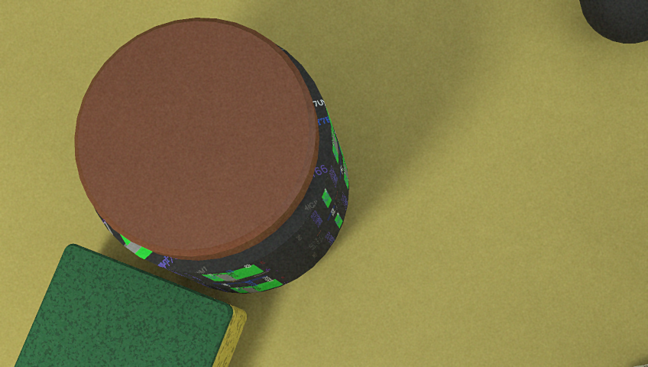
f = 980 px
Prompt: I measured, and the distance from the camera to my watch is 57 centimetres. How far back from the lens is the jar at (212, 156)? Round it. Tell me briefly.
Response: That's 32 centimetres.

